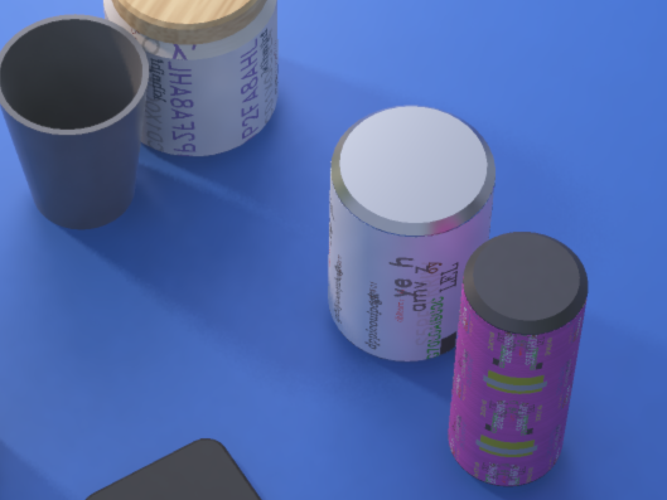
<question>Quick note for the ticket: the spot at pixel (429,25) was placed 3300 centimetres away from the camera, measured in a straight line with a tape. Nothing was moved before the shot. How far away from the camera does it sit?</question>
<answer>It looks closer to 133.4 centimetres, so I'd double-check that 3300 centimetres.</answer>
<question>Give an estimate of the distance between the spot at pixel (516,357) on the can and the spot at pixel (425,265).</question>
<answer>8.2 centimetres</answer>
